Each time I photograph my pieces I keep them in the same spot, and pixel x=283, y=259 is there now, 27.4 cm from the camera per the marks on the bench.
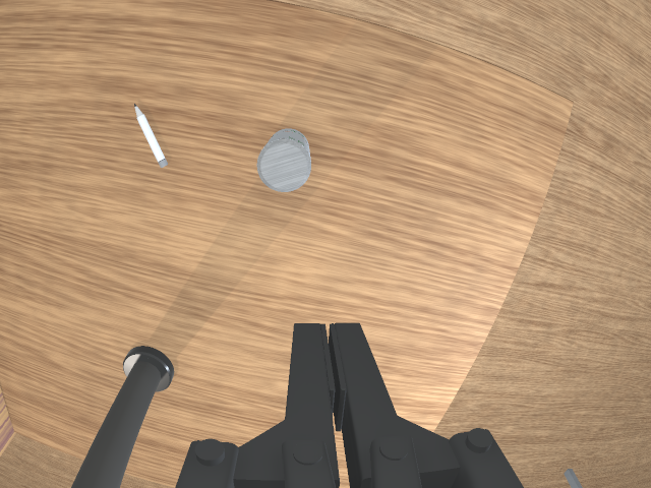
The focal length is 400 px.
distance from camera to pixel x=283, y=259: 27.4 cm
